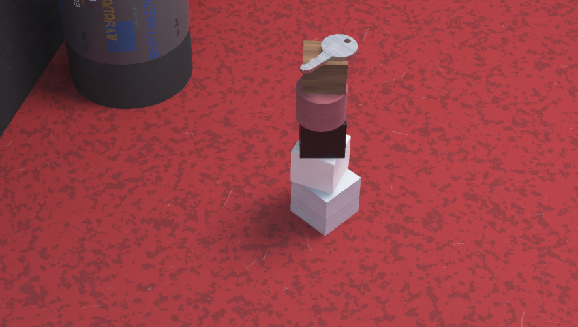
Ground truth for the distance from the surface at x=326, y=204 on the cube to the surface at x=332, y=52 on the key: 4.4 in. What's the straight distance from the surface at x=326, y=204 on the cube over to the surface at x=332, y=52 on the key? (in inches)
4.4 in.

